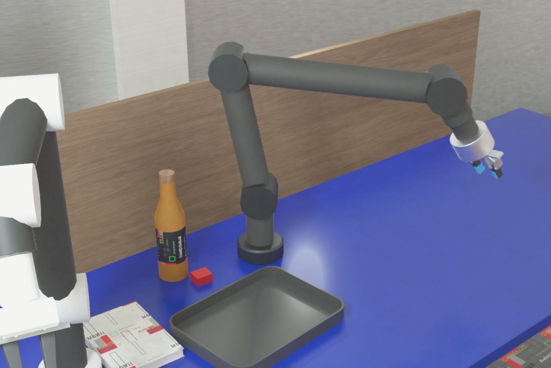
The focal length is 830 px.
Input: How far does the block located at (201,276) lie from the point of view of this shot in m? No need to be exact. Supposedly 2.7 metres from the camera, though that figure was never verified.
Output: 1.7 metres.
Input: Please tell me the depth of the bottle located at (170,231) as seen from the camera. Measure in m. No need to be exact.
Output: 1.6 metres.
